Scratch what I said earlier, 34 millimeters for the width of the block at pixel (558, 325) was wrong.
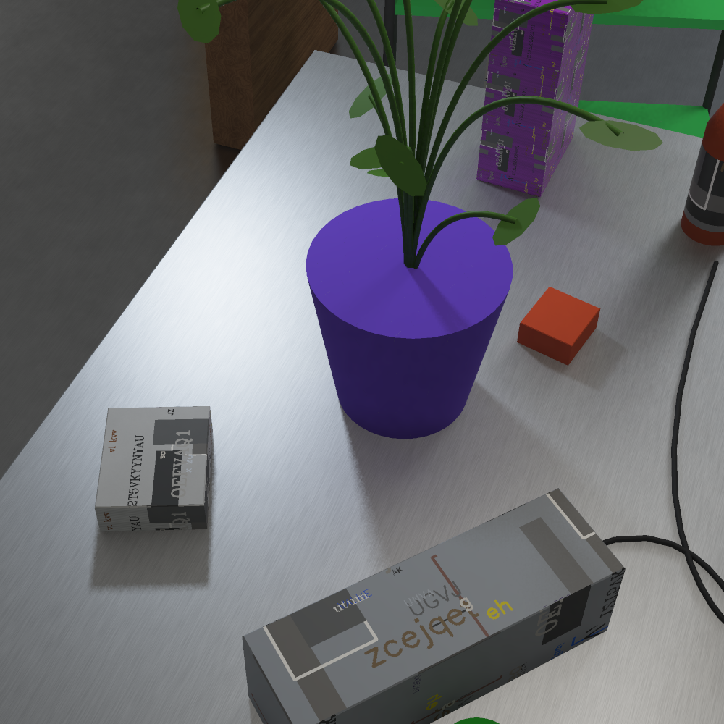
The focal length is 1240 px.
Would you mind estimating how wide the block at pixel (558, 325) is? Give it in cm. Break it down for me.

Distance from the camera: about 94.8 cm
Edge pixels: (529, 312), (587, 338)
Apparent span = sqrt((587 - 529)^2 + (338 - 312)^2) = 64 px
Physical span = distance from the camera * apparent span / focal length = 94.8 * 64 / 1240 = 4.9 cm
